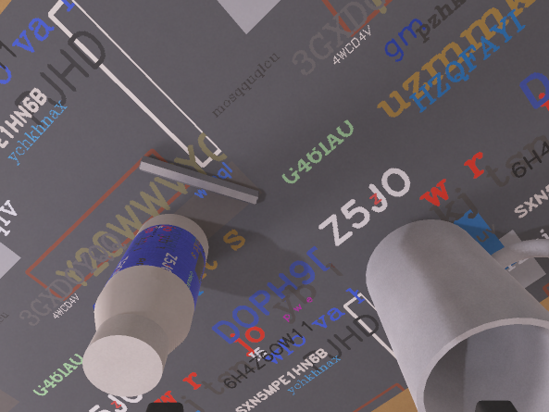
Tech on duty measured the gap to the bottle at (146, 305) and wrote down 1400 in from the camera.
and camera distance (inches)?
I think there's been a mix-up: it looks like 6.9 in, not 1400 in.
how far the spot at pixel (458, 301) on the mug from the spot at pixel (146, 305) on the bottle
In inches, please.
5.2 in
